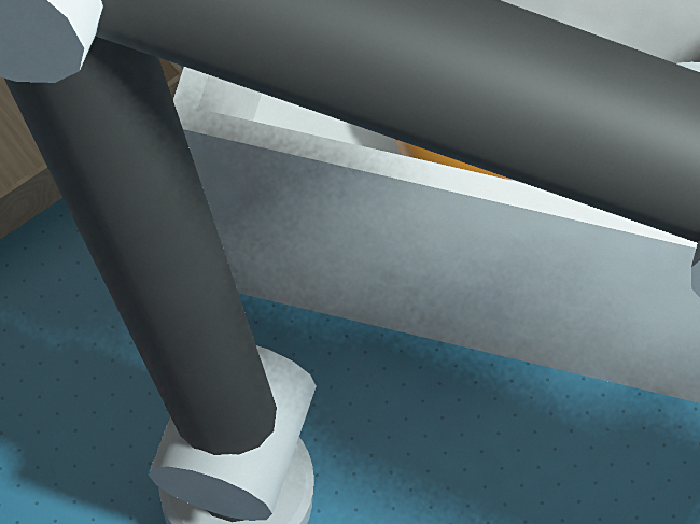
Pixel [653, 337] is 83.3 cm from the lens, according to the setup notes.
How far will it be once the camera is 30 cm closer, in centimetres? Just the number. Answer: 53.3
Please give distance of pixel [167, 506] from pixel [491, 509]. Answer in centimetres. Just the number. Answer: 16.3
